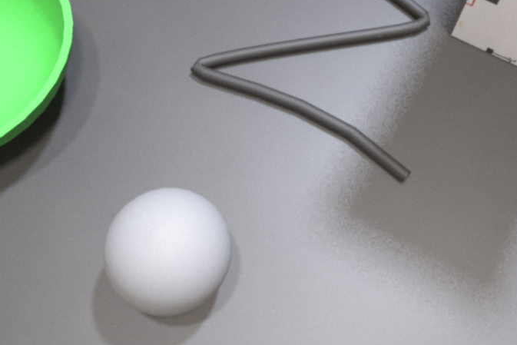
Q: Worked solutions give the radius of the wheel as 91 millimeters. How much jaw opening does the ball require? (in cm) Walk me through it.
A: Distance from the camera ≈ 18.5 cm
Opposite edges: (110, 223), (223, 280)
Size in the image = √((223 − 110)² + (280 − 223)²) = 127 px
Focal length ≈ 570 px
Real size = distance from the camera × size in the image / focal length = 18.5 × 127 / 570 = 4.1 cm
